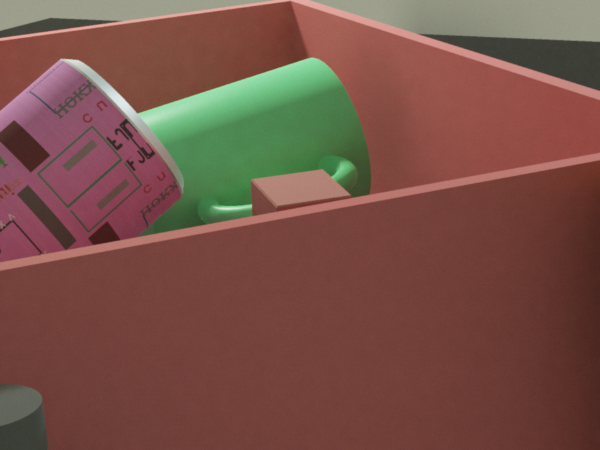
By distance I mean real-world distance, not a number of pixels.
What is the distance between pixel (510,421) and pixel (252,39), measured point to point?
40.1 centimeters
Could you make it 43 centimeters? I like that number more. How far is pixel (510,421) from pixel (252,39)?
40.1 centimeters
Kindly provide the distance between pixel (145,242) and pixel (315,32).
40.7 centimeters
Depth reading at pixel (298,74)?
76 centimeters
